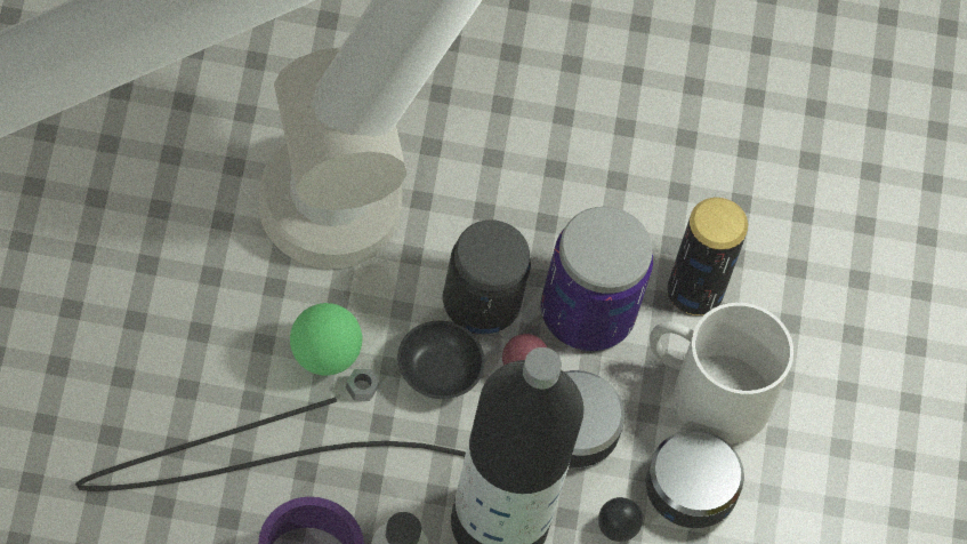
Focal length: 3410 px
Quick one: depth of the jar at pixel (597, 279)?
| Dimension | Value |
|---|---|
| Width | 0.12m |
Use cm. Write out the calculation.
Real size ≈ 12.0 cm (from the question)
Opposite edges: (549, 266), (644, 291)
Size in the image = √((644 − 549)² + (291 − 266)²) = 98 px
Distance from the camera = focal length × real size ÷ size in the image = 3410 × 12.0 ÷ 98 = 417.6 cm
